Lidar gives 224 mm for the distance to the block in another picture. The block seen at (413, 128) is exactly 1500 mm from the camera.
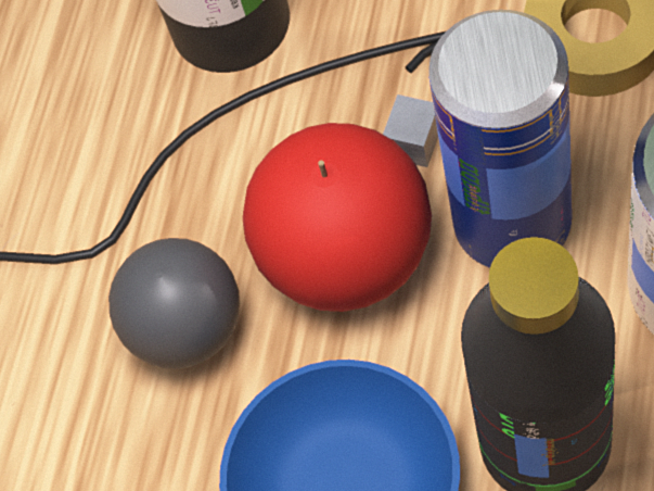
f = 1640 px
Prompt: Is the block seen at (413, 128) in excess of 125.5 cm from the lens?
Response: yes

